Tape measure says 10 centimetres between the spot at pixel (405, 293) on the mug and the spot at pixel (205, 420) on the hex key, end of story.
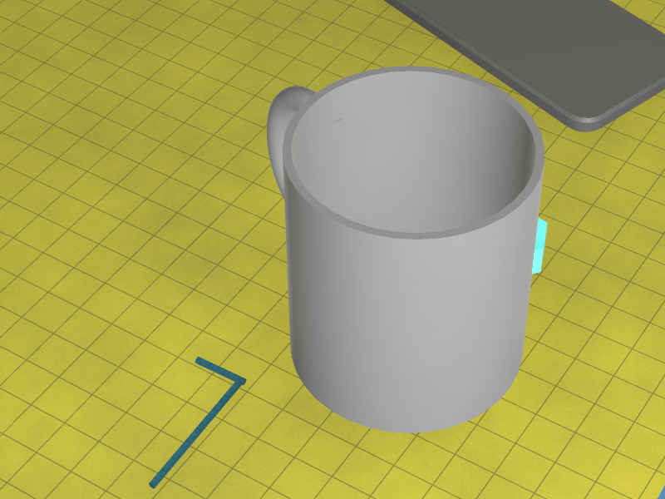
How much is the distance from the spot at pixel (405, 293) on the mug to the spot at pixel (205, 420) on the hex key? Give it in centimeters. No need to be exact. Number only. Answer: 10
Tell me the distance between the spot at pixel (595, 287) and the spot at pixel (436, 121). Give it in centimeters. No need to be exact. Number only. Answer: 10
